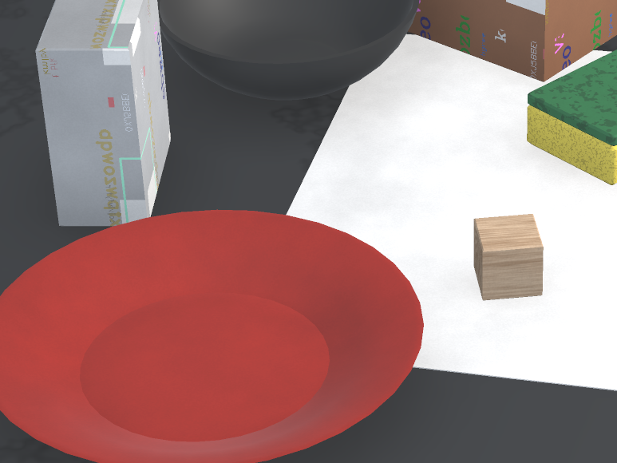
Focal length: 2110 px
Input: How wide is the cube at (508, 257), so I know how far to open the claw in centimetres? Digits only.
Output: 3
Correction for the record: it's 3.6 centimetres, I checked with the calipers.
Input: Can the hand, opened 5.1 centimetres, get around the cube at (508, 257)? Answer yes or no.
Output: yes
